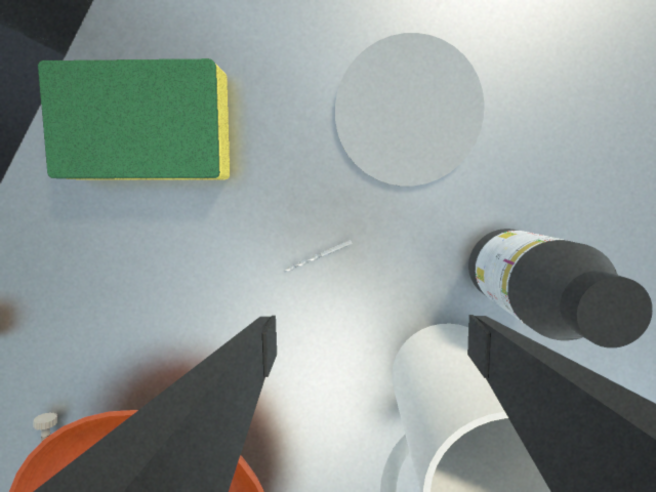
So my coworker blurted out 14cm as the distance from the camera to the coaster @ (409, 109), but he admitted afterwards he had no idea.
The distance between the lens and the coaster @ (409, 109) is 26.2cm.
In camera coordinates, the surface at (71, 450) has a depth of 28cm.
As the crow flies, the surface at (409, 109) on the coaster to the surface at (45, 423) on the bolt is 33.5cm.
